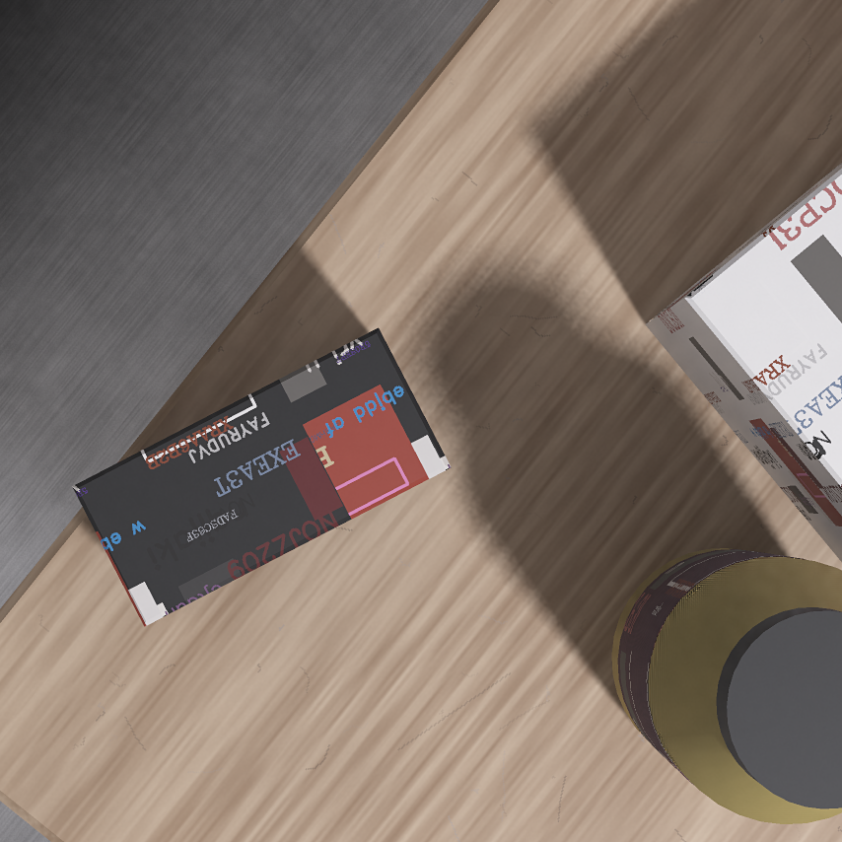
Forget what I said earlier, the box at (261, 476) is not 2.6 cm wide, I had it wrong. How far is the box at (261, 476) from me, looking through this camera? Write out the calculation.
Real size ≈ 2.8 cm
Opposite edges: (225, 407), (297, 547)
Size in pixels = √((297 - 225)² + (547 - 407)²) = 157 px
Focal length ≈ 2630 px
Distance = focal length · real size / size in pixels = 2630 · 2.8 / 157 = 46.9 cm
